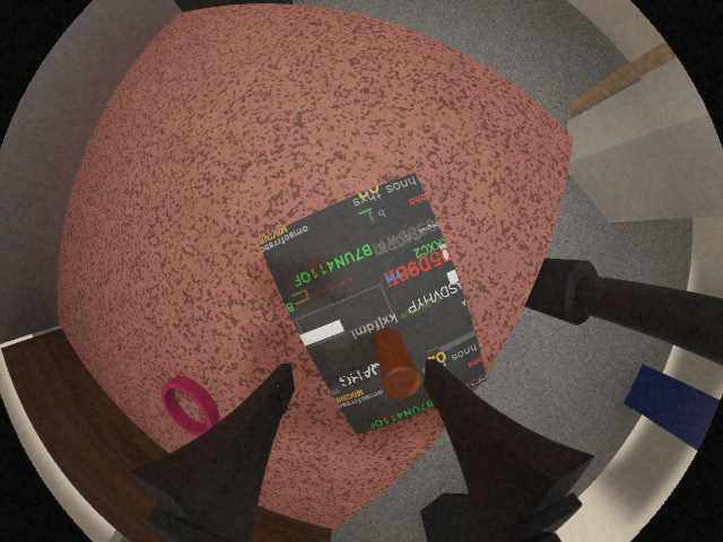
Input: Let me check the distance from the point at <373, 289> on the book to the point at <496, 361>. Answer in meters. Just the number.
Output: 1.05
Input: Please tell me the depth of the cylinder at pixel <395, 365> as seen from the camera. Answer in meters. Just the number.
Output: 0.137
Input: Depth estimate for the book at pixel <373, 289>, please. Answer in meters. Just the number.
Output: 0.209
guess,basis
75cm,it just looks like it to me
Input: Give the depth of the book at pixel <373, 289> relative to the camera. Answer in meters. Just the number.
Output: 0.209
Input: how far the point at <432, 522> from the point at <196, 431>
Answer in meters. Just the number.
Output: 1.71
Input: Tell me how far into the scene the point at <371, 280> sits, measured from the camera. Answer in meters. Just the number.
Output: 0.208
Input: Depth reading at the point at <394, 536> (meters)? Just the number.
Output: 1.085
